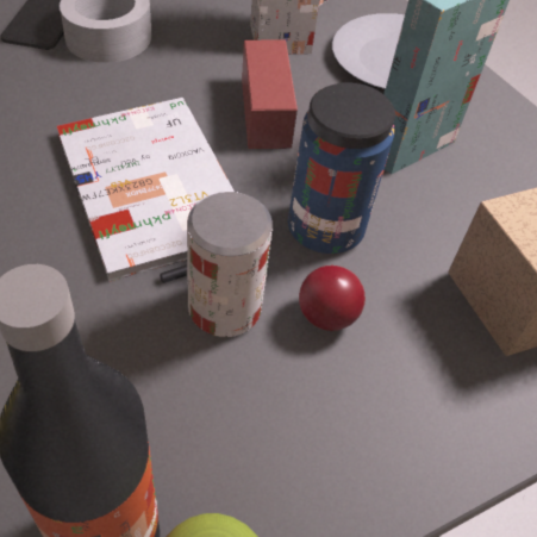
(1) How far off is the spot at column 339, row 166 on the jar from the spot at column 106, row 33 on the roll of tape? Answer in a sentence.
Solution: The direct distance between the spot at column 106, row 33 on the roll of tape and the spot at column 339, row 166 on the jar works out to 39.1 cm.
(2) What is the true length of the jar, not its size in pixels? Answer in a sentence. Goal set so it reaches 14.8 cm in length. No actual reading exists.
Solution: The true length of the jar, not its pixel size, is 16 cm.
